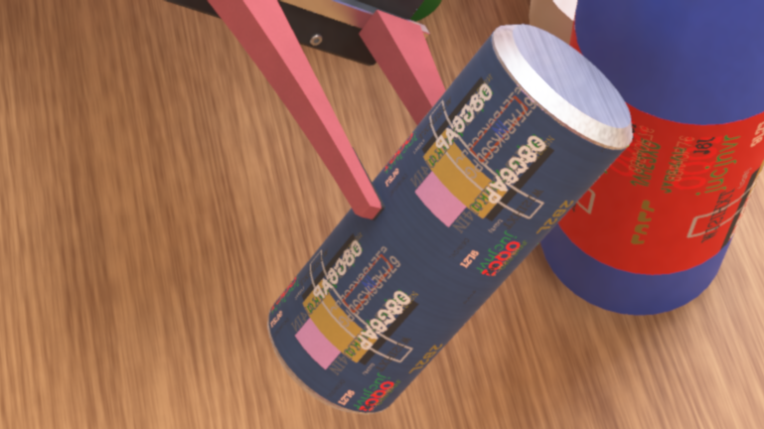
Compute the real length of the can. Maybe 139 millimeters.
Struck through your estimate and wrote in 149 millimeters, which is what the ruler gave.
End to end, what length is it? 149 millimeters.
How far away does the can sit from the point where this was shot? 438 millimeters from the camera.
